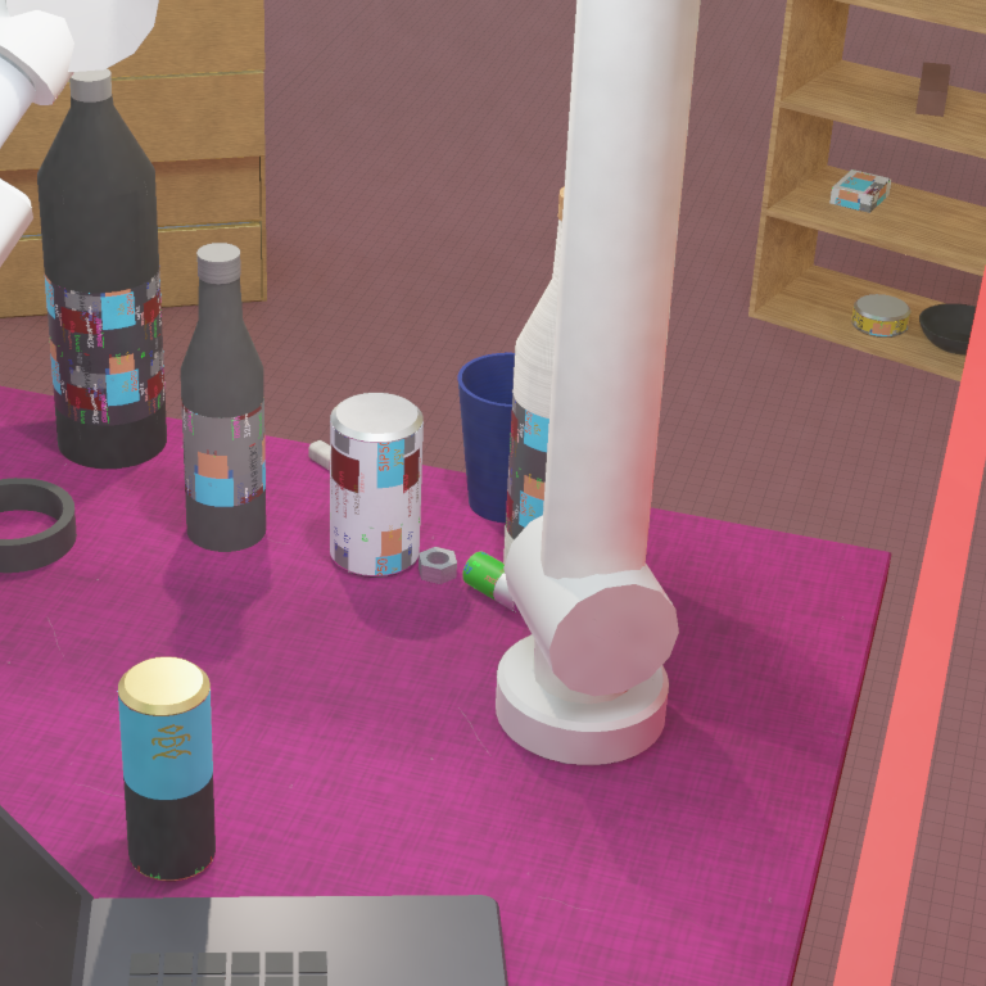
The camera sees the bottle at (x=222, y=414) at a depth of 150 cm.
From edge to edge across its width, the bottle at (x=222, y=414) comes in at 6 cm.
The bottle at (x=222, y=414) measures 6 cm across.
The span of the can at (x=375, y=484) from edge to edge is 7 cm.
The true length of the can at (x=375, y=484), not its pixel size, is 14 cm.
